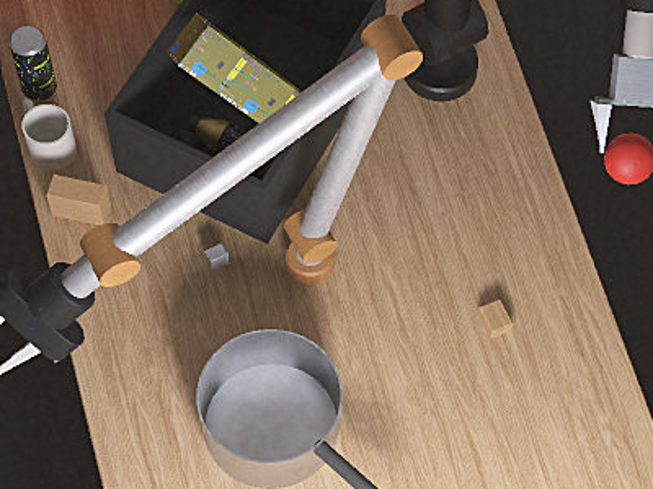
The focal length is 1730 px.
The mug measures 0.07 meters across.
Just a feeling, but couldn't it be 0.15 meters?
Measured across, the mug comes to 0.07 meters.
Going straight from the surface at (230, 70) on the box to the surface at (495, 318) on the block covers 0.53 meters.
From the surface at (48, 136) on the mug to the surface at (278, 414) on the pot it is 0.58 meters.
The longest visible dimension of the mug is 0.1 meters.
